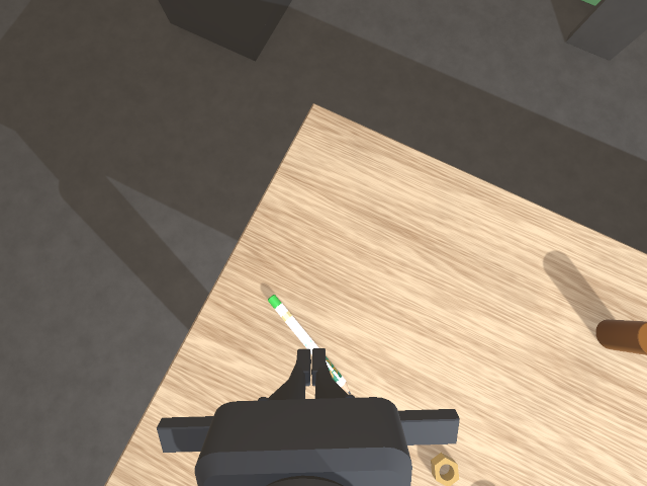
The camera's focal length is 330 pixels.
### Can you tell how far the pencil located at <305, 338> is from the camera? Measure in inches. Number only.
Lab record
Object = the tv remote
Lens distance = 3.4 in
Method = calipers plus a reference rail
11.5

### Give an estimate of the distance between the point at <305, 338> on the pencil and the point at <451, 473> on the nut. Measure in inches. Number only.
6.4

